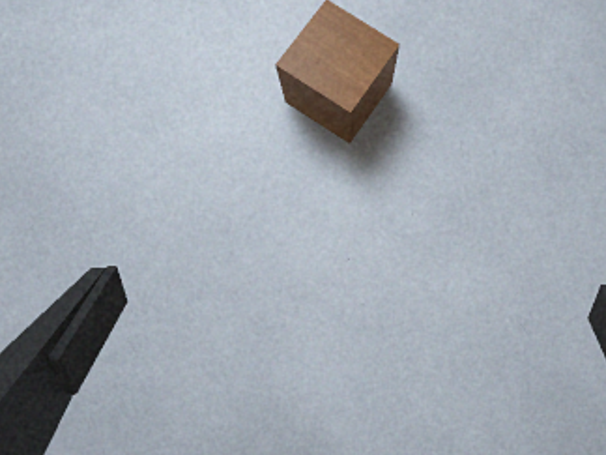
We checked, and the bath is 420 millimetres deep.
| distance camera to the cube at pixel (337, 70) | 193 millimetres. |
